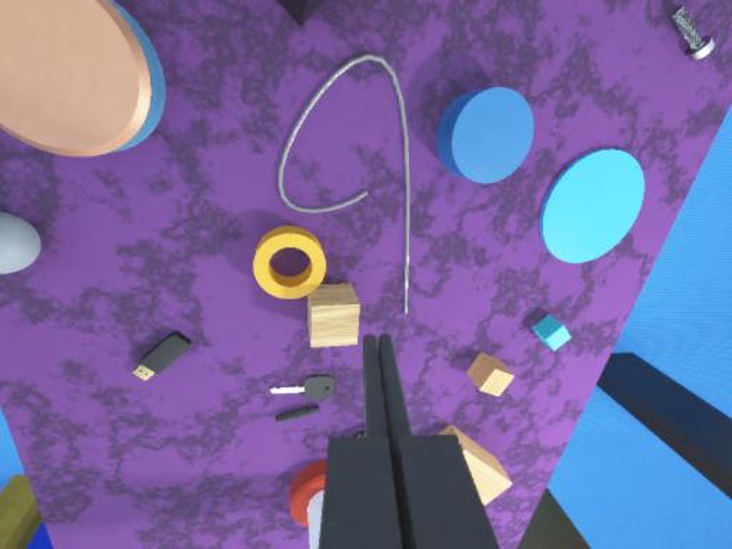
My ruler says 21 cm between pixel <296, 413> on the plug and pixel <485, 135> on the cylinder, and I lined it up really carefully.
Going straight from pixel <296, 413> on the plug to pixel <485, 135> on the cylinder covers 21 cm.
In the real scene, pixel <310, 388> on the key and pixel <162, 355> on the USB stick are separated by 9.4 cm, point to point.
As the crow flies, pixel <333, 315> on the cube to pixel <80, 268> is 13.1 cm.
